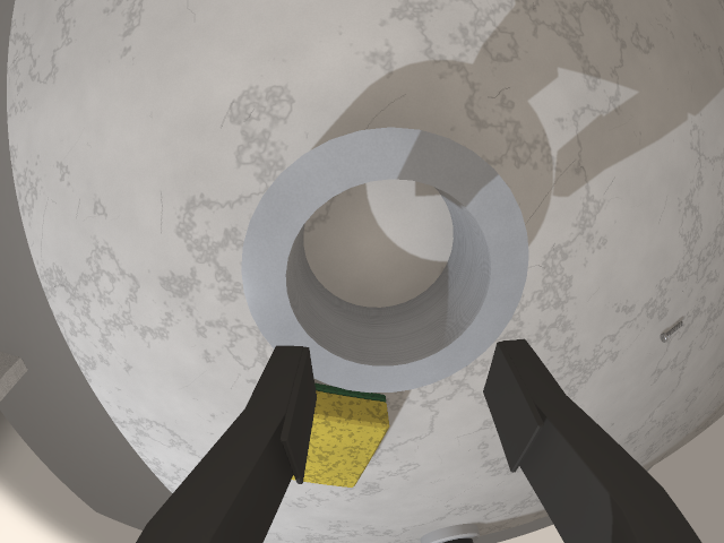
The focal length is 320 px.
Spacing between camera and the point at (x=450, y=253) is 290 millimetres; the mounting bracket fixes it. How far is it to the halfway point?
145 millimetres.
